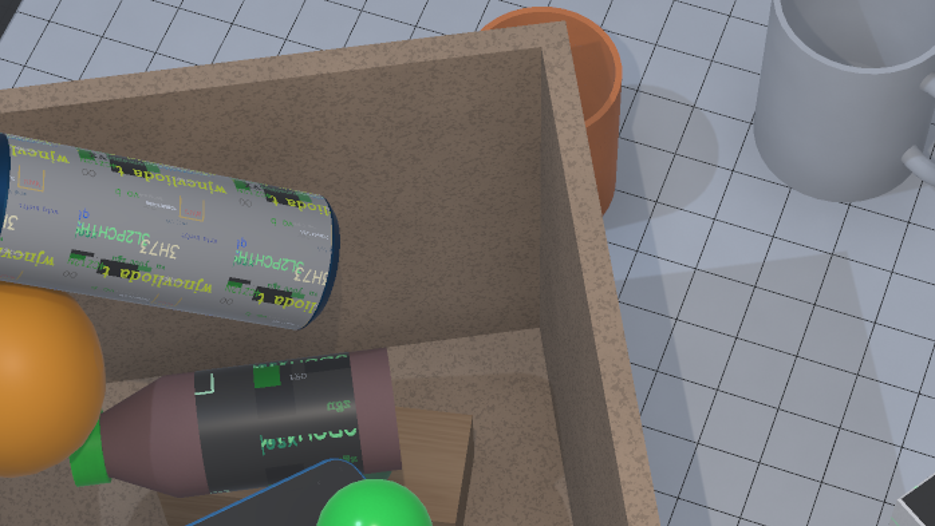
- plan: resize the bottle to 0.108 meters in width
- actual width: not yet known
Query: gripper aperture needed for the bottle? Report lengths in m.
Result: 0.048
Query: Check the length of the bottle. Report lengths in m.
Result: 0.124
